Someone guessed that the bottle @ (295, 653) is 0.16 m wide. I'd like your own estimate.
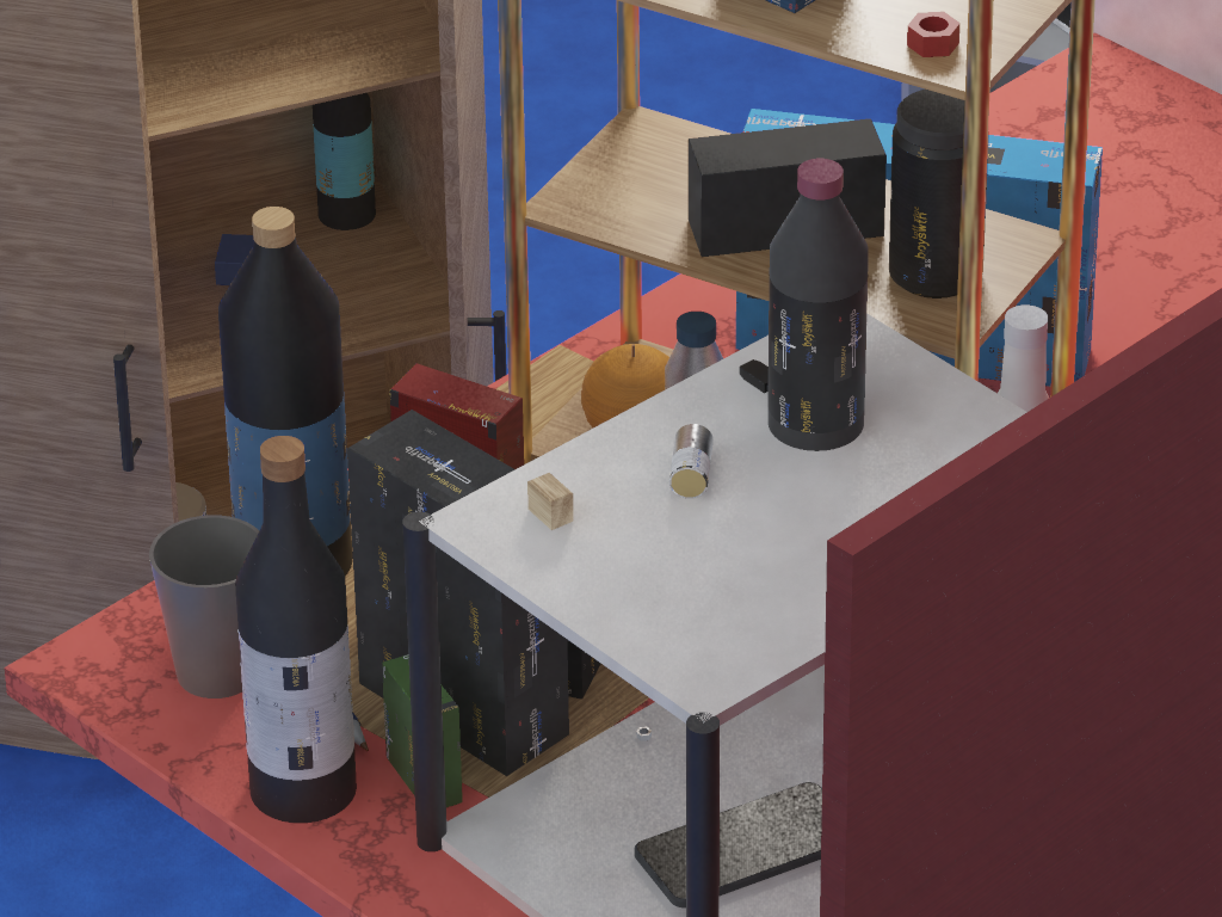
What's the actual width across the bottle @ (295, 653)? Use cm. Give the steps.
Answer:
Depth ≈ 342.2 cm
Opposite edges: (239, 632), (347, 626)
Apparent span = √((347 - 239)² + (632 - 626)²) = 108 px
Focal length ≈ 4970 px
Physical span = depth · apparent span / focal length = 342.2 · 108 / 4970 = 7.4 cm
